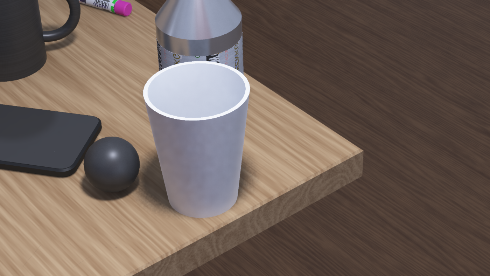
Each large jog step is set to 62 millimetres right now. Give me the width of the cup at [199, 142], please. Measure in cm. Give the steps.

Distance ≈ 75.5 cm
Endpoints: (152, 133), (243, 144)
Apparent size = √((243 - 152)² + (144 - 133)²) = 92 px
Focal length ≈ 1050 px
True size = distance × apparent size / focal length = 75.5 × 92 / 1050 = 6.6 cm
